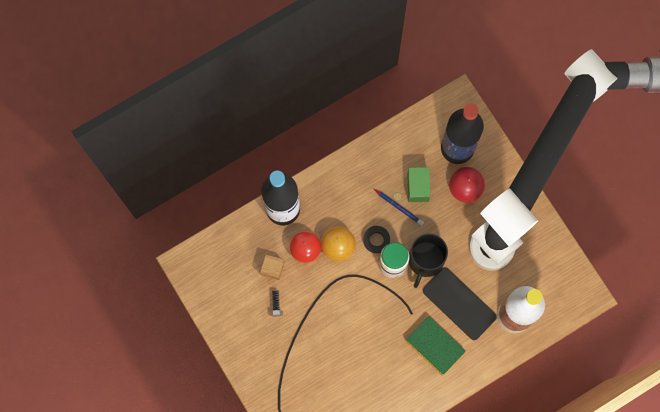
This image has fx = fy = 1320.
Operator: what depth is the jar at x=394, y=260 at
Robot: 2.78 m
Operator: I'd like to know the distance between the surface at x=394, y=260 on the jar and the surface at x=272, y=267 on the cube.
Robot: 0.27 m
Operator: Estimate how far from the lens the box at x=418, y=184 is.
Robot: 2.88 m
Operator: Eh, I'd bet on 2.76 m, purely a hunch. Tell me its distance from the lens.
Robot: 2.88 m
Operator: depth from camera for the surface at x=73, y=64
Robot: 3.64 m
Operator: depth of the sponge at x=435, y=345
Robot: 2.83 m
